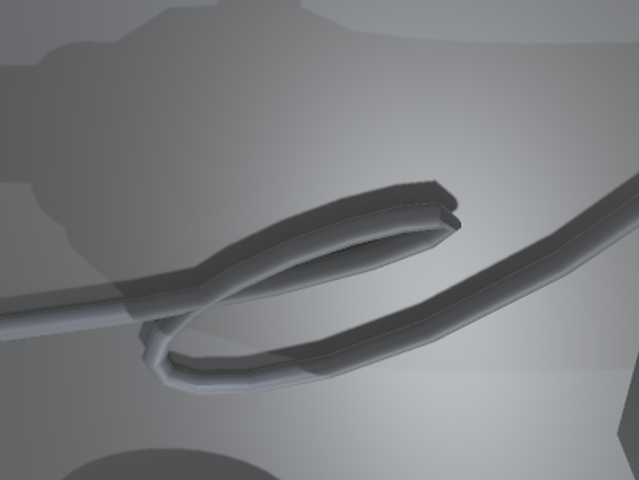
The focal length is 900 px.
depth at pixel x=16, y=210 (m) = 0.21
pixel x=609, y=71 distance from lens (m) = 0.19
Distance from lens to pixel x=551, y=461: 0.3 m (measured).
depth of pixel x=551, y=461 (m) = 0.3
